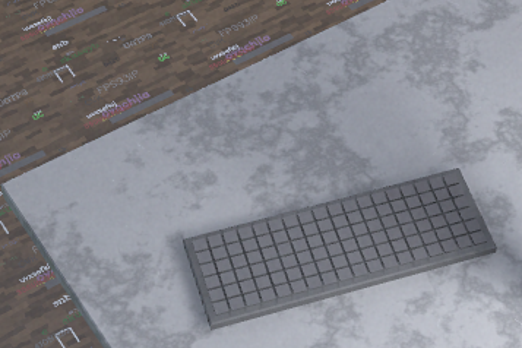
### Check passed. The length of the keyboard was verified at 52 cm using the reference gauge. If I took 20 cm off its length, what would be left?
32 cm

